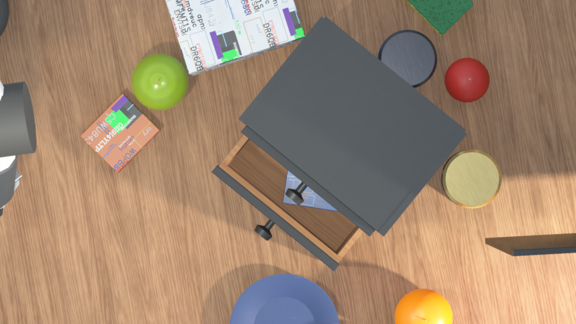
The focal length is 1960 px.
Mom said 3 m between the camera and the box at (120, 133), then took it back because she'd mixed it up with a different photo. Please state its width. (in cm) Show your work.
Distance ~ 282.6 cm
Opposite edges: (99, 154), (141, 111)
Size in pixels = sqrt((141 - 99)**2 + (154 - 111)**2) = 60 px
Real size = distance * size in pixels / focal length = 282.6 * 60 / 1960 = 8.7 cm
